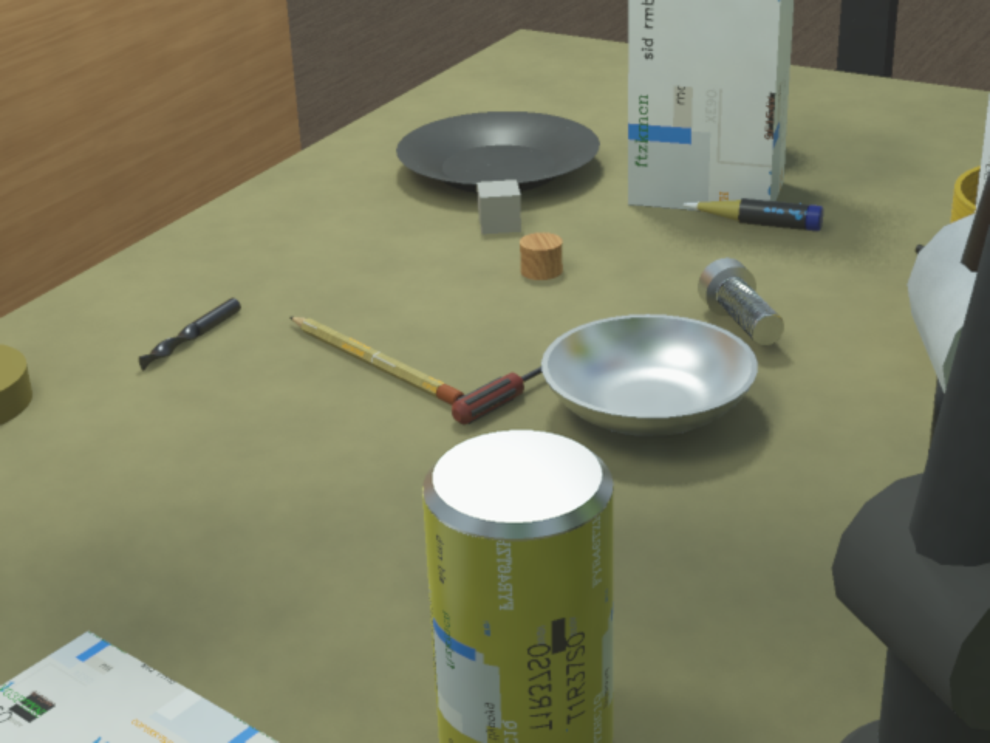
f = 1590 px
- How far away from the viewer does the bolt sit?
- 88.3cm
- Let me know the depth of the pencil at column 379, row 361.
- 86.8cm
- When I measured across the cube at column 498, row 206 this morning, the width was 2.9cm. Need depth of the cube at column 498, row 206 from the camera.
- 110.3cm
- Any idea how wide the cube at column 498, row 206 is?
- 2.9cm
